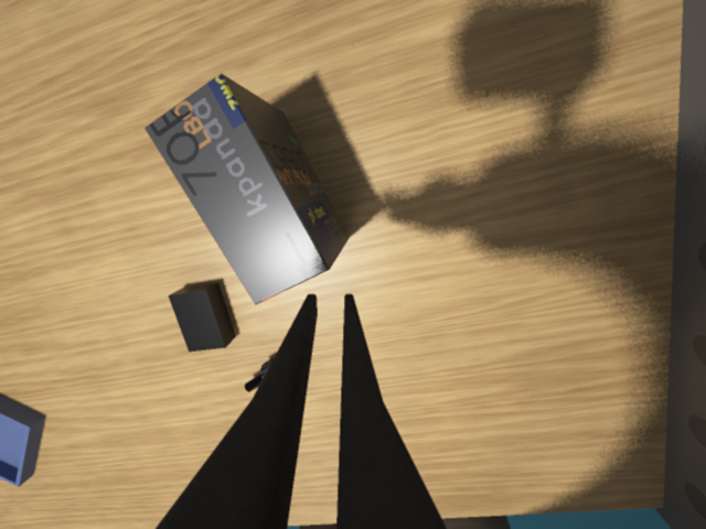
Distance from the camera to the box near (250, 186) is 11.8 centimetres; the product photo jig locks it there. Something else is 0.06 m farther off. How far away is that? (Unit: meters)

It works out to 0.178 m.

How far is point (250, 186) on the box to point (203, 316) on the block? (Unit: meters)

I get 0.124 m.

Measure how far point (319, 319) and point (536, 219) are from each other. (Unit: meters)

I get 0.152 m.

